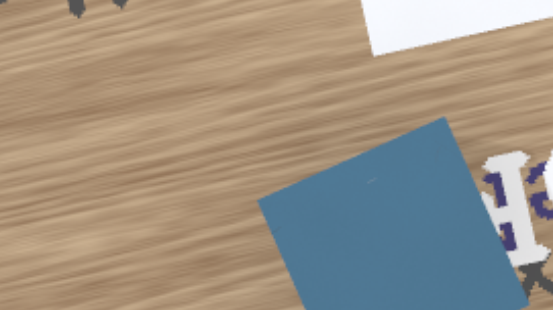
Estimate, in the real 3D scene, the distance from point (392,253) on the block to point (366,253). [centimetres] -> 0.5
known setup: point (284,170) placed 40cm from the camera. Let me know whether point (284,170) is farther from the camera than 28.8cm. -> yes
